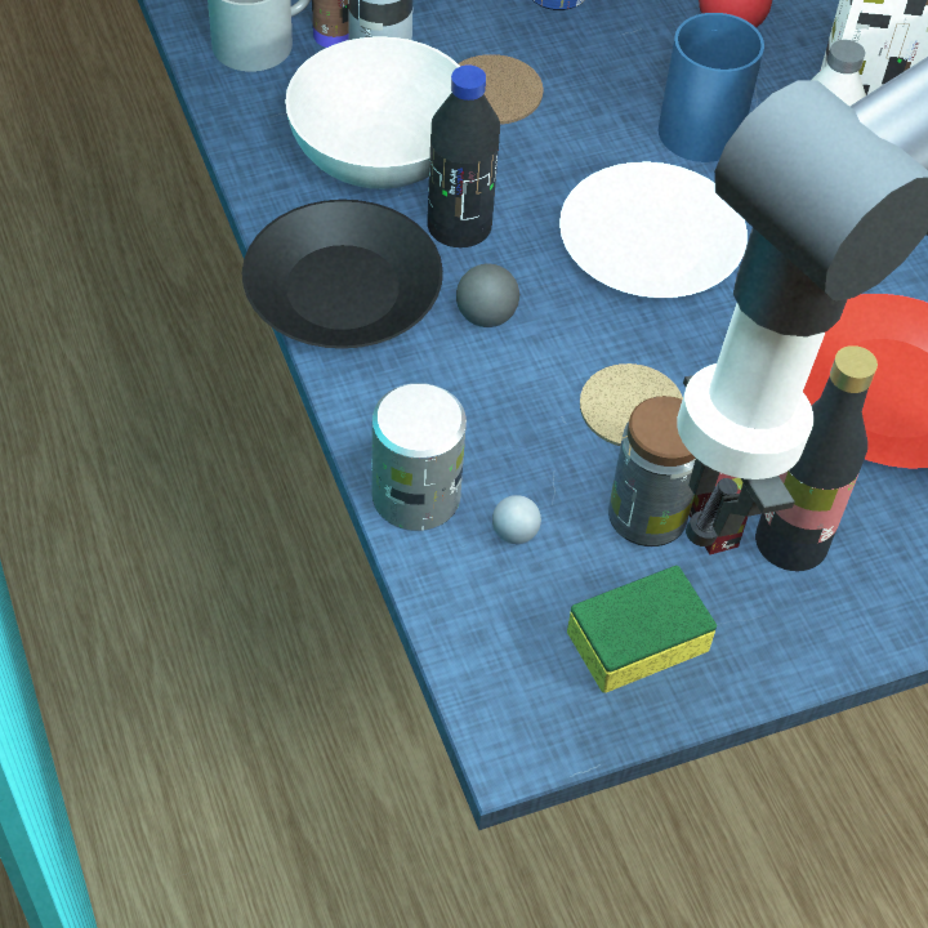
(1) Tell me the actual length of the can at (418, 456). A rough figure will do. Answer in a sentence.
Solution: I'd put the can at (418, 456) at 0.12 m.
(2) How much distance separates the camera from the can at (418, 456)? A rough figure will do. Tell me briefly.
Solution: 1.34 m or so.
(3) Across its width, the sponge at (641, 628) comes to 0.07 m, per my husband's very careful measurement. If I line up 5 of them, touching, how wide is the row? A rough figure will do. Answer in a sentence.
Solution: That comes to 0.35 m.
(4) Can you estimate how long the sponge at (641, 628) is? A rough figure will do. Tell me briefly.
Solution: 0.1 m end to end.
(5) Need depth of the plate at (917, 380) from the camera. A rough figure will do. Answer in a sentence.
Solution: The camera is 1.51 m from the plate at (917, 380).
